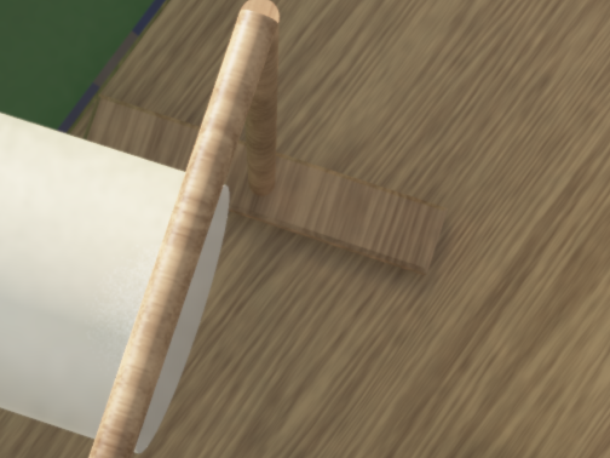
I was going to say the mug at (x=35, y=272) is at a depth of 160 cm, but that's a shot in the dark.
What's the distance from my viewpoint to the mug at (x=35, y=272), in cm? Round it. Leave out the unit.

74

